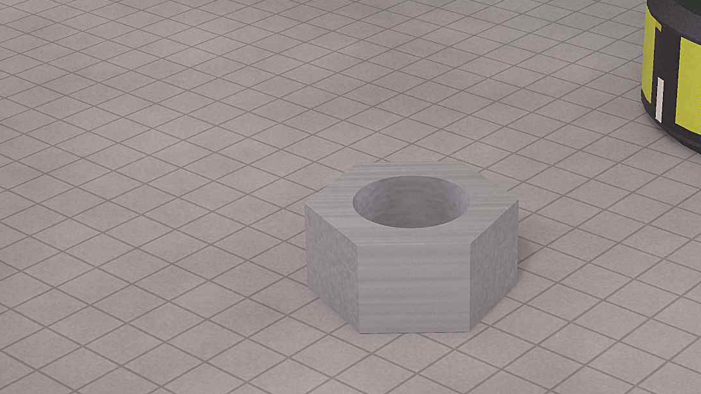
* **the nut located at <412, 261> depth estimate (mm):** 329
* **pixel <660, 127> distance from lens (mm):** 424
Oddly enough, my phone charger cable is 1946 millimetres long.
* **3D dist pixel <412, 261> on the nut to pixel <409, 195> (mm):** 31
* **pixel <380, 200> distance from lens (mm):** 356
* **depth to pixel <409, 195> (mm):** 357
